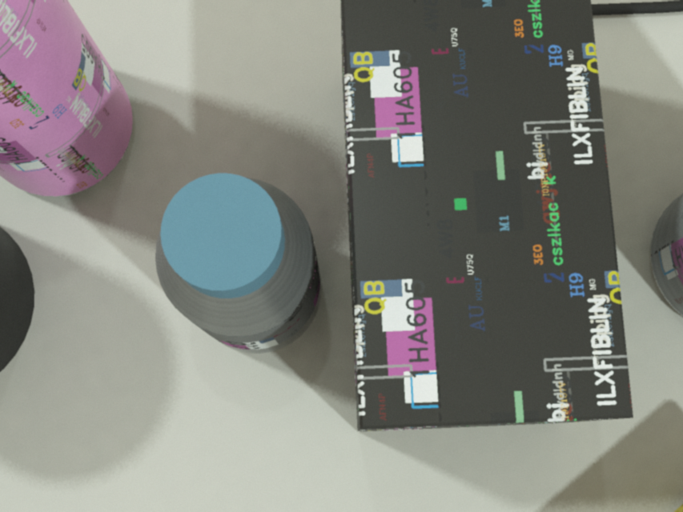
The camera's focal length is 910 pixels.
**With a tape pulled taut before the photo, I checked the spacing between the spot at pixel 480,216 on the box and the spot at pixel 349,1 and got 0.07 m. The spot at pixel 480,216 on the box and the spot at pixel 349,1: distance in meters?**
0.07 m

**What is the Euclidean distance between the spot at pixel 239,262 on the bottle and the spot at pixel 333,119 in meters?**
0.117 m

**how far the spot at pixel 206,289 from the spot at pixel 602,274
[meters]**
0.102 m

